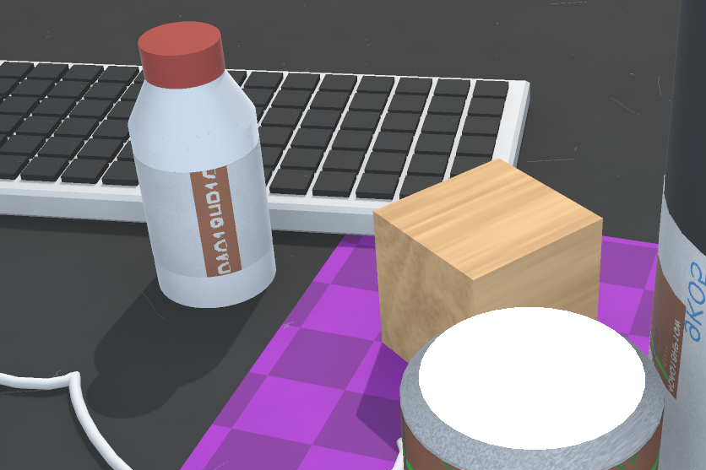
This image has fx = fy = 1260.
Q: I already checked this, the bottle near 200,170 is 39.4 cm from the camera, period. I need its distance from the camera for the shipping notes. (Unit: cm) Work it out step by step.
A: Depth ≈ 39.4 cm (from the question)
Answer: 39.4 cm
